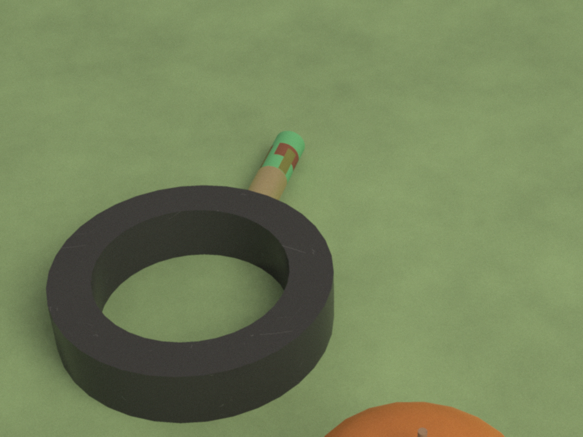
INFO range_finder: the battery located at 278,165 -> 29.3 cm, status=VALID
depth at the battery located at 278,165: 29.3 cm
